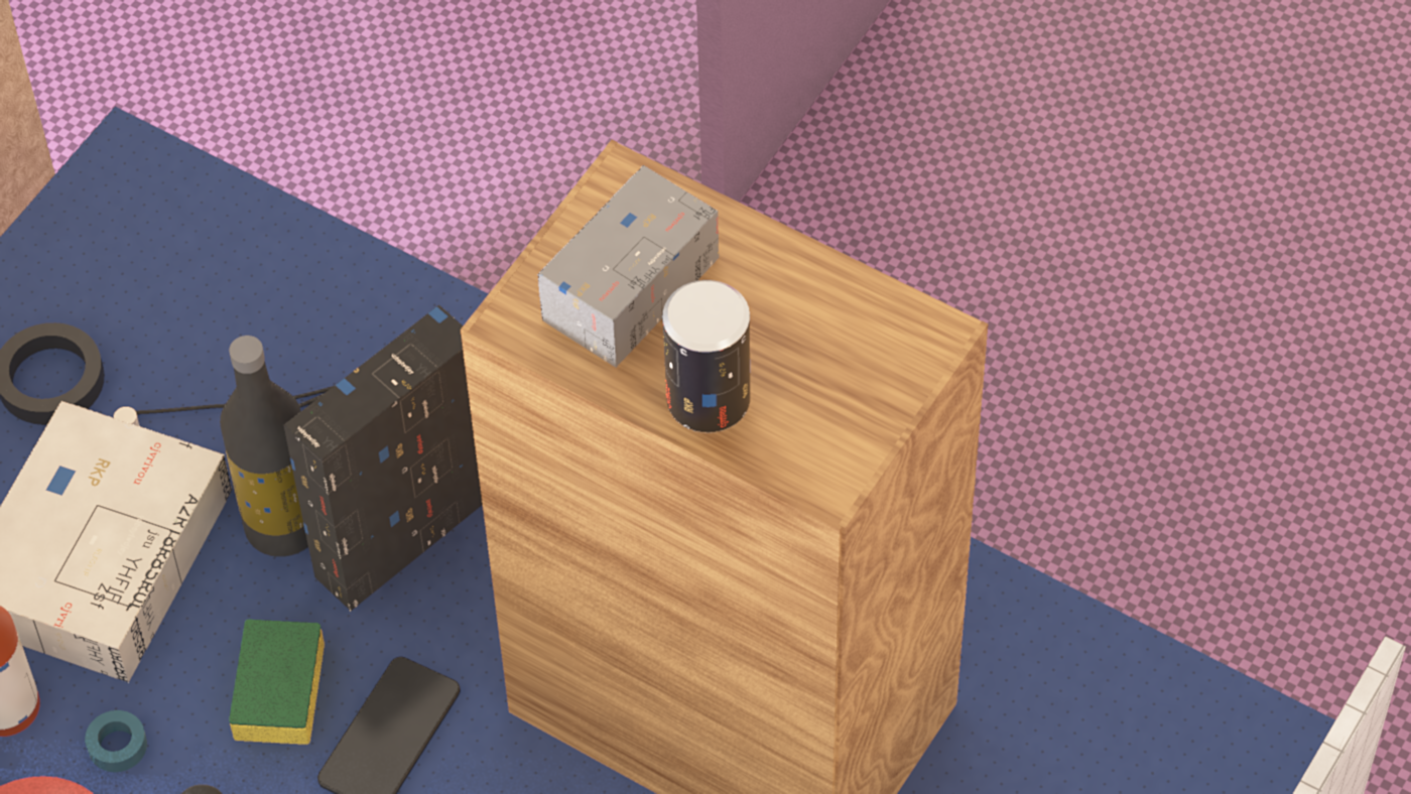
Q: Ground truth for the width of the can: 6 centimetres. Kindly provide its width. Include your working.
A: Actual span ≈ 6.0 cm, as given
There's nothing to calculate: the width is 6.0 cm.
